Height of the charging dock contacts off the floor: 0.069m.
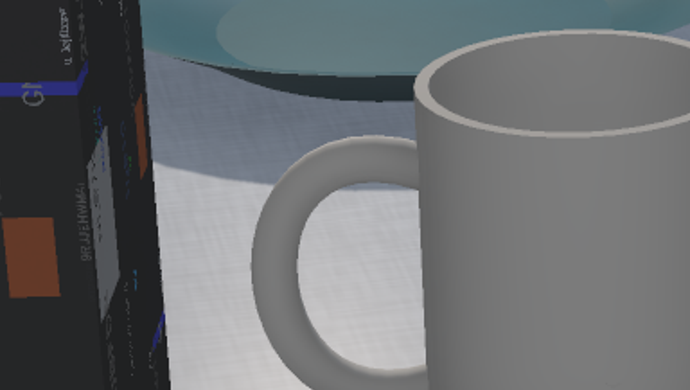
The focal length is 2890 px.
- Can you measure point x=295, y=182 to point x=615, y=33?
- 0.08m.
